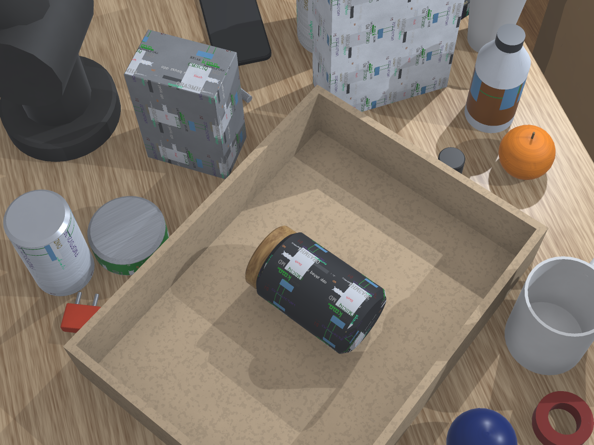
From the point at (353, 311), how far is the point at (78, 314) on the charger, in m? 0.296
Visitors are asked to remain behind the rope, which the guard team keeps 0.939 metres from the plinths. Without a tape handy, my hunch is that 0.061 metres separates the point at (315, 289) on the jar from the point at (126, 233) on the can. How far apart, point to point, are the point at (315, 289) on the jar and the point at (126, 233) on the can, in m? 0.226
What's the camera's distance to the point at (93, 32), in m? 1.172
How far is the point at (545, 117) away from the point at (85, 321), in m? 0.583
